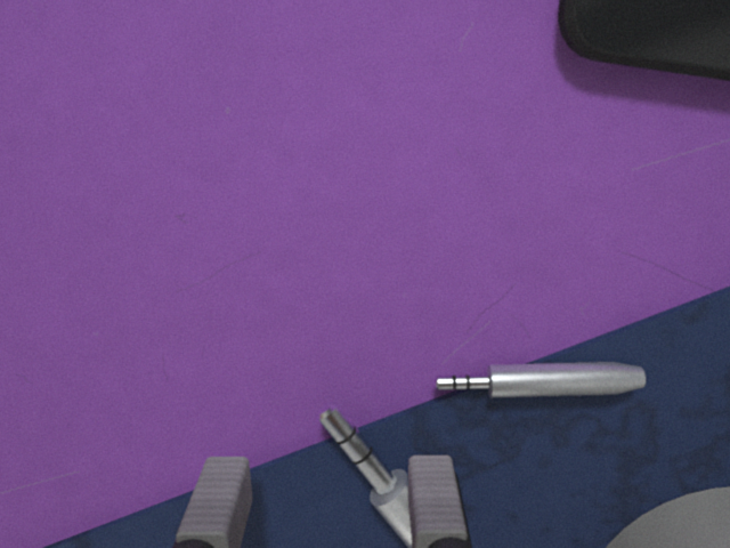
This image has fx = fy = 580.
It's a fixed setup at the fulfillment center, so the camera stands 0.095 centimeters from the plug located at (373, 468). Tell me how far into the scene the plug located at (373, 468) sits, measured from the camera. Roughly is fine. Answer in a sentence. That 0.095 centimeters doesn't fit this picture. I'd estimate 15 centimeters.
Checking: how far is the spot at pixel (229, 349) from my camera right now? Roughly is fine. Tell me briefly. Maybe 16 centimeters.
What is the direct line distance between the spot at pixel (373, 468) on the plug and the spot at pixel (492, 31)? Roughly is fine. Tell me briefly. Estimated: 11 centimeters.
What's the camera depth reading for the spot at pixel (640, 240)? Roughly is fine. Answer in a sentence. It's roughly 14 centimeters from the lens.
